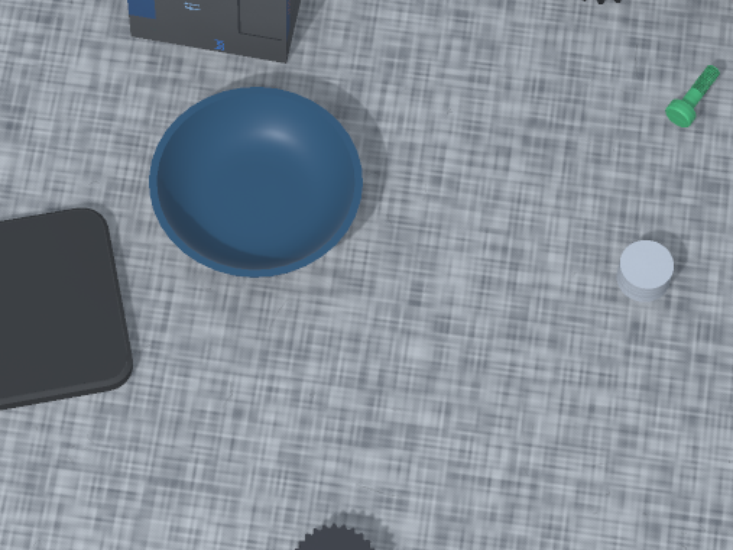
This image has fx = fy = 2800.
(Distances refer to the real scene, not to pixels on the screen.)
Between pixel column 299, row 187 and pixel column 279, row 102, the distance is 3.3 centimeters.
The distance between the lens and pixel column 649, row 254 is 104.8 centimeters.
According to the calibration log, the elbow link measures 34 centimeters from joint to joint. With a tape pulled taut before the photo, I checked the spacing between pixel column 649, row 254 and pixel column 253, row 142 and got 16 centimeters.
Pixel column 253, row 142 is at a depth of 109.5 centimeters.
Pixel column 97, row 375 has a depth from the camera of 104.7 centimeters.
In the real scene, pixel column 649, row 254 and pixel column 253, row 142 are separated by 16 centimeters, point to point.
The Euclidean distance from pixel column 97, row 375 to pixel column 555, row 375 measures 17.3 centimeters.
